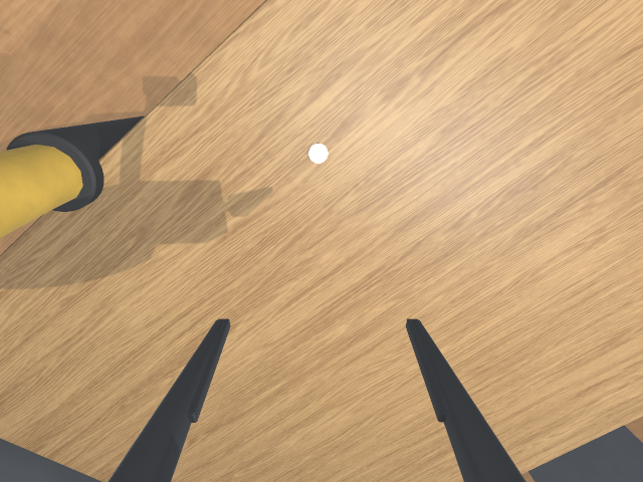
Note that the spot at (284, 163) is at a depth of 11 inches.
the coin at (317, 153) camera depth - 11 inches.
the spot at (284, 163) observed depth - 11 inches.
